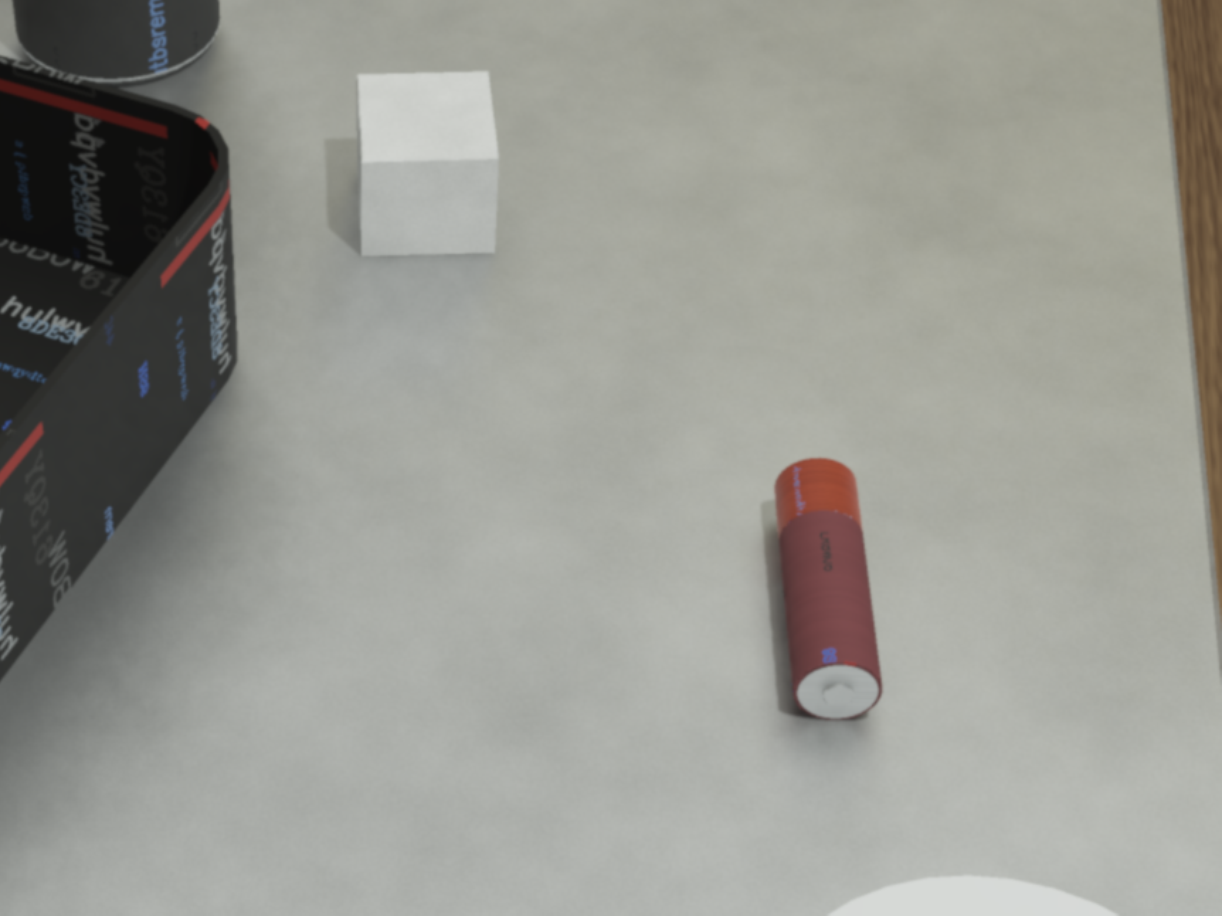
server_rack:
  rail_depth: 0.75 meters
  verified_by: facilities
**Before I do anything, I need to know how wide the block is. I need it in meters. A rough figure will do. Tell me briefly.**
It measures about 0.04 meters.

